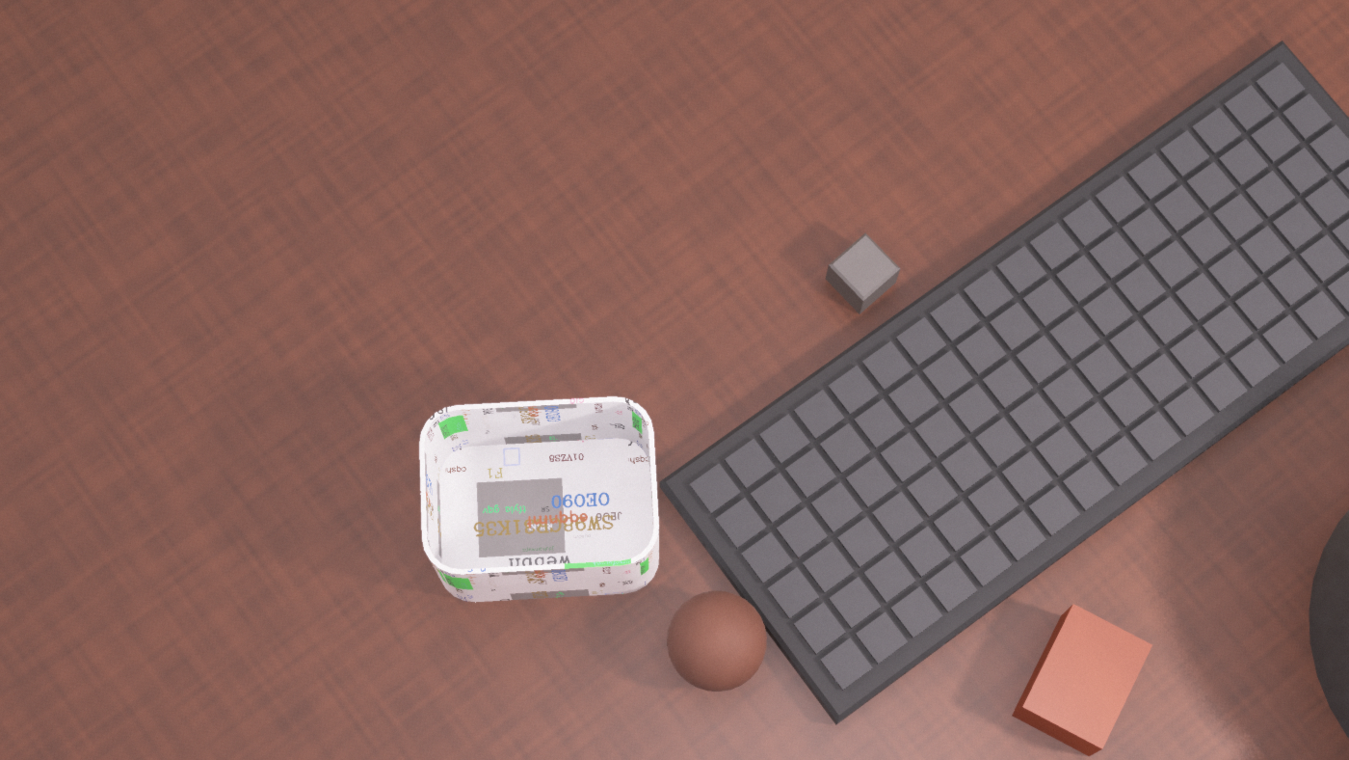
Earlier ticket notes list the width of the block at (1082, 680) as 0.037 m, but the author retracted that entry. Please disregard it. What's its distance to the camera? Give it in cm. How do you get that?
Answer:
Actual span ≈ 3.9 cm
Edges: (1040, 659), (1124, 702)
Span in pixels = √((1124 - 1040)² + (702 - 659)²) = 94 px
Focal length ≈ 2220 px
Depth = focal length × actual span / span in pixels = 2220 × 3.9 / 94 = 92.1 cm
